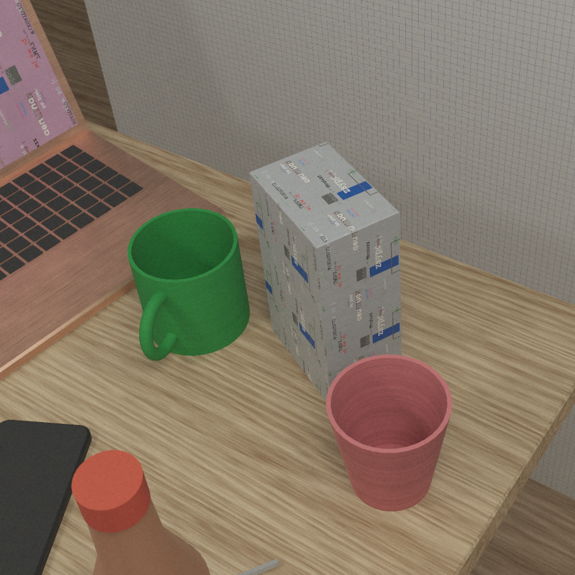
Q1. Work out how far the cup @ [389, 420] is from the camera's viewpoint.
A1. The distance from the camera to the cup @ [389, 420] is 66.8 cm.

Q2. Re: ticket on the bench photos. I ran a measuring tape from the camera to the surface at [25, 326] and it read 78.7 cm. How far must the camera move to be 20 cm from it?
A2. Going by the figure you gave, it's 58.7 cm.

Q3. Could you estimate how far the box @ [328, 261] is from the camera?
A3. The depth of the box @ [328, 261] is 61.5 cm.

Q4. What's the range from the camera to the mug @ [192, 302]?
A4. Along the camera's viewing axis, the mug @ [192, 302] is 72.2 cm out.

